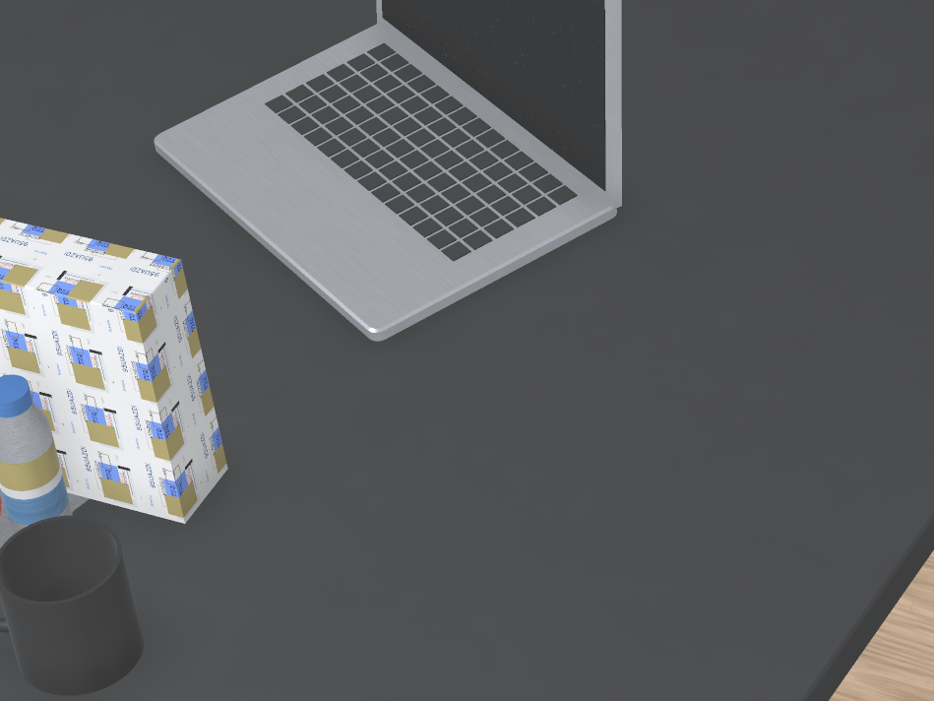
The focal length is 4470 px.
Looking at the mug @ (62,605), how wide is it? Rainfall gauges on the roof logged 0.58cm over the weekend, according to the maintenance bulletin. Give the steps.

Distance ≈ 296.4 cm
Edge pixels: (12, 645), (125, 565)
Apparent size = √((125 − 12)² + (645 − 565)²) = 138 px
Physical size = distance × apparent size / focal length = 296.4 × 138 / 4470 = 9.2 cm
